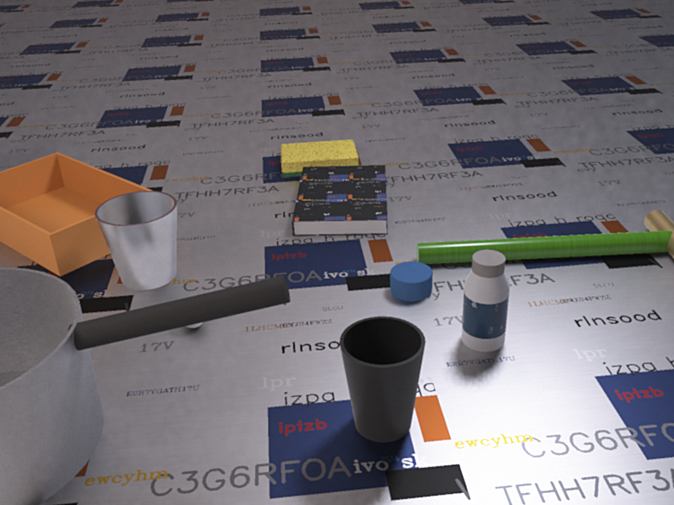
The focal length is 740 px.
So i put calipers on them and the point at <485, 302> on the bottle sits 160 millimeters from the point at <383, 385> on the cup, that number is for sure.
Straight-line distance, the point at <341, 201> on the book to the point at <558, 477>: 485 millimeters.
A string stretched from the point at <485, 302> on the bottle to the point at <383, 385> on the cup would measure 160 millimeters.
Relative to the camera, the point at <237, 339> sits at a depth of 730 millimeters.
